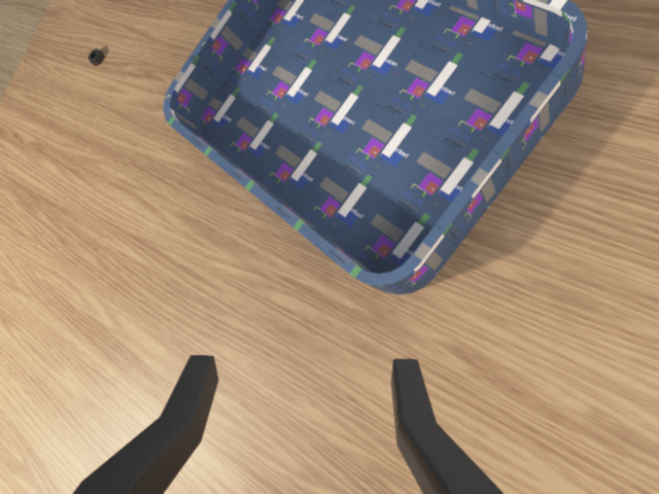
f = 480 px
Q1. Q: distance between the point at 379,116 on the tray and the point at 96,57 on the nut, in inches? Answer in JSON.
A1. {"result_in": 15}

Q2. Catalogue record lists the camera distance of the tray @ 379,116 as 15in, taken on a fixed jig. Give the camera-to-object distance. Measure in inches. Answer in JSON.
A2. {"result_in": 15}

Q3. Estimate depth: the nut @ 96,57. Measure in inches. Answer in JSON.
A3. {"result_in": 22}

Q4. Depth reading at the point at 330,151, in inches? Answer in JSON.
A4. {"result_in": 15}

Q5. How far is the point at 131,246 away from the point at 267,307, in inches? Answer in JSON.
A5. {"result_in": 7}

